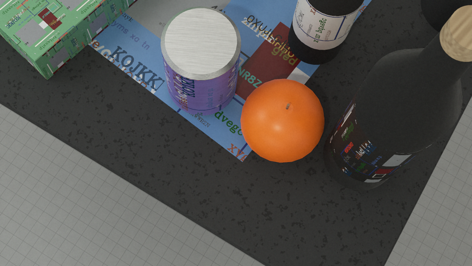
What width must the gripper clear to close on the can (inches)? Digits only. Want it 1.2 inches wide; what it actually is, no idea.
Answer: 2.7
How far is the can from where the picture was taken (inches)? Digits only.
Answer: 22.5
